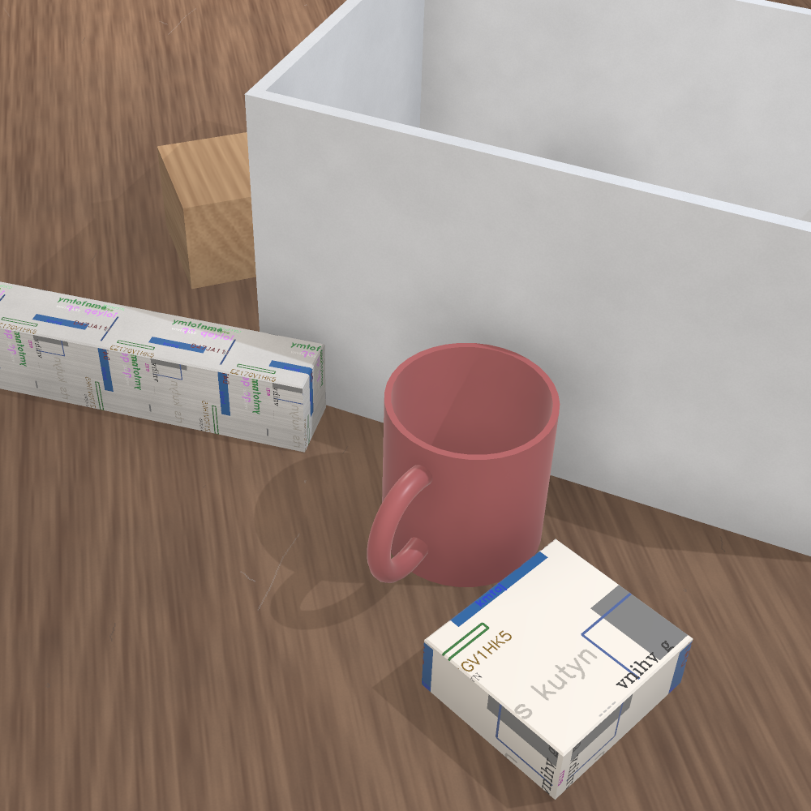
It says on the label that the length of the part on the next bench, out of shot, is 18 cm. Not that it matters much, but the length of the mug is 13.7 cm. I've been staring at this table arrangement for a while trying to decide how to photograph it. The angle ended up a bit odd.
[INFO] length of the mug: 13.7 cm.
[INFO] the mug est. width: 9 cm.
